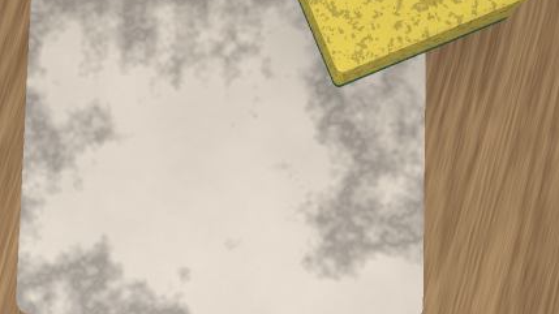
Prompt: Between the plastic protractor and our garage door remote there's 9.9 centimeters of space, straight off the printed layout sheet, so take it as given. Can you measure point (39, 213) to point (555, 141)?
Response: Roughly 27.6 centimeters.

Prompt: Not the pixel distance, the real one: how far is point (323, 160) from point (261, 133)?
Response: Roughly 3.6 centimeters.

